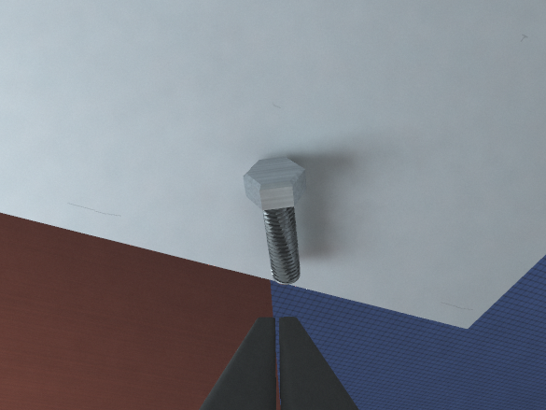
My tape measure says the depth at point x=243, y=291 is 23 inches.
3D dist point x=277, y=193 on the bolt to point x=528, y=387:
72.4 inches
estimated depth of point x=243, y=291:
23 inches
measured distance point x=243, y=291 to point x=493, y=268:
16.3 inches
